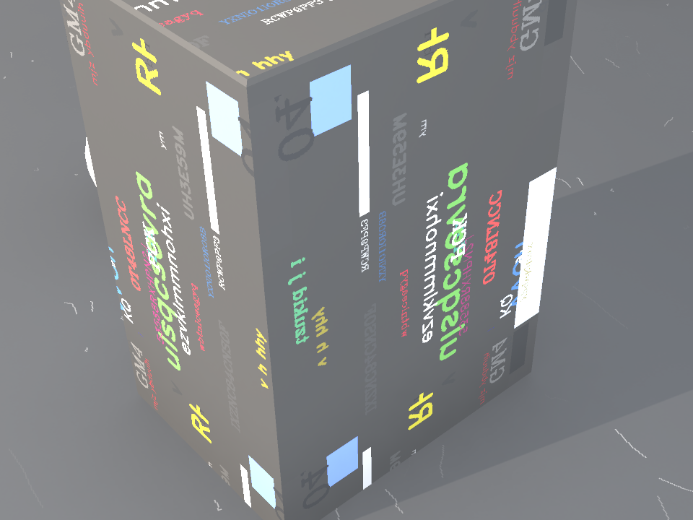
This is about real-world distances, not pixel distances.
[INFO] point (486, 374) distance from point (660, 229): 10 cm
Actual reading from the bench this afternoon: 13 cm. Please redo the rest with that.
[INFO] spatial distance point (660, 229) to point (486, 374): 13 cm
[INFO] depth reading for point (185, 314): 31 cm
